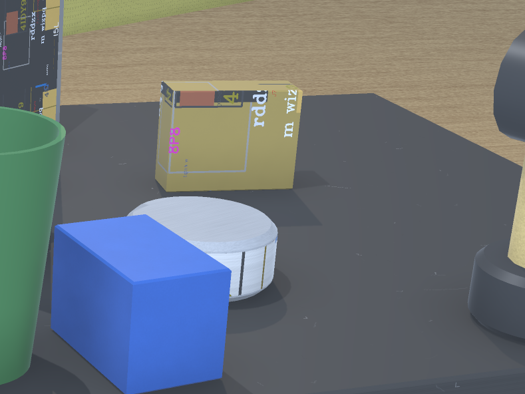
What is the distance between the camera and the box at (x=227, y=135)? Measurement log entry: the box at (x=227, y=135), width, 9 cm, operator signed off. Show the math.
True size = 9.0 cm (from the question)
Endpoints: (158, 136), (297, 136)
Apparent size = 297 - 158 = 139 px
Focal length: about 1390 px
Distance from the camera = focal length * true size / apparent size = 1390 * 9.0 / 139 = 90.0 cm
